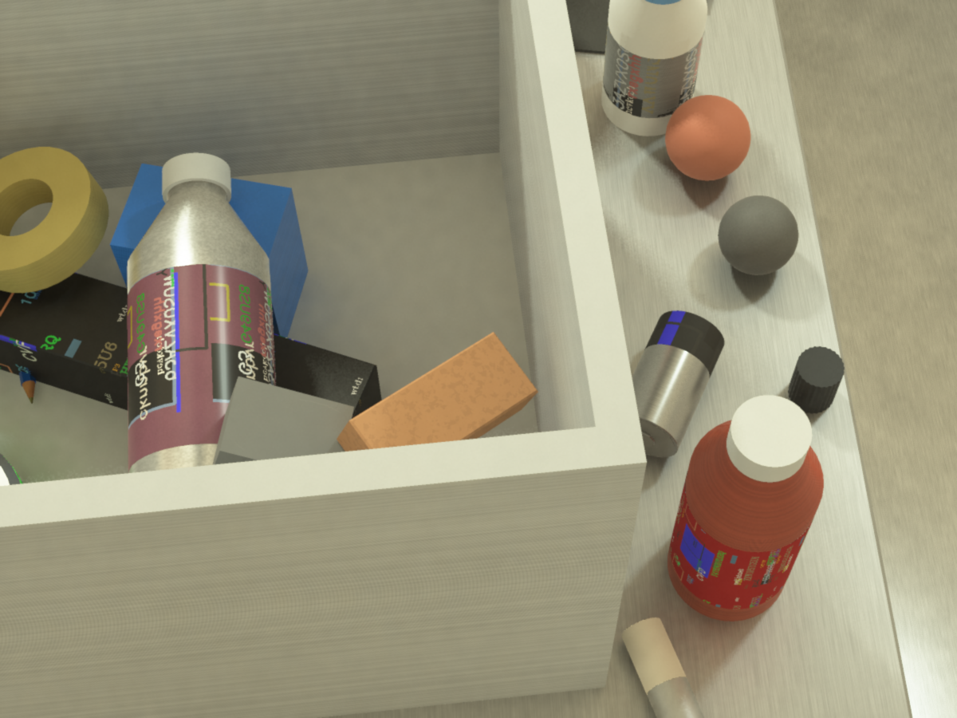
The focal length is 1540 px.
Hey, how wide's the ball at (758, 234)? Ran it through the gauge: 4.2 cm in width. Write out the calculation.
Real span = 4.2 cm (your figure)
Answer: 4.2 cm
